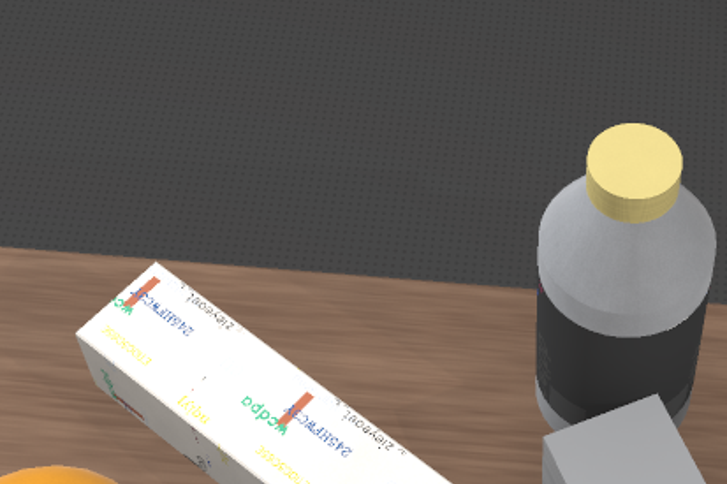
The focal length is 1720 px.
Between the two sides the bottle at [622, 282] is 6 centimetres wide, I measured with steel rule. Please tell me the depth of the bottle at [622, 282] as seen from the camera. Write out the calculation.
Actual size: about 6.0 cm (given)
Opposite edges: (537, 275), (709, 279)
Size in the image = sqrt((709 - 537)^2 + (279 - 275)^2) = 172 px
Distance = focal length * actual size / size in the image = 1720 * 6.0 / 172 = 60.0 cm
